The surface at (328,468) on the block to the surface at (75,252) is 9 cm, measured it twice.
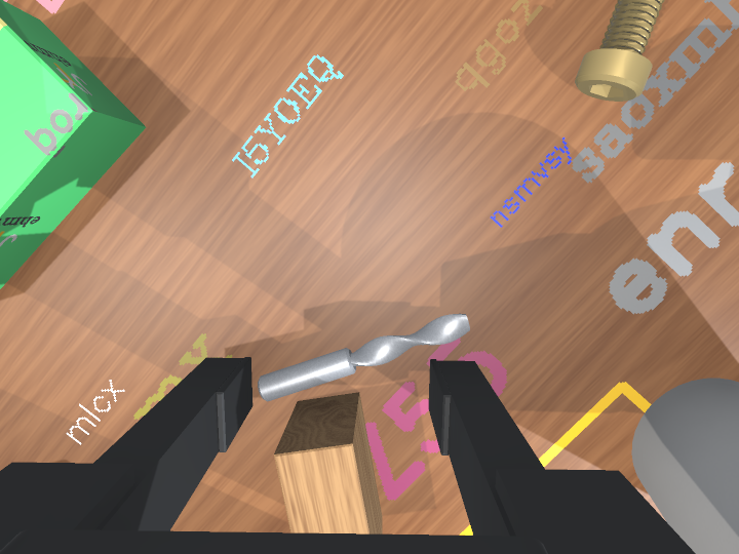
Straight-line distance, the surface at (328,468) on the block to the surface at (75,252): 9 cm.
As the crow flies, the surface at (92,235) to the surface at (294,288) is 6 cm.
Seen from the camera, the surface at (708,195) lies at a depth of 11 cm.
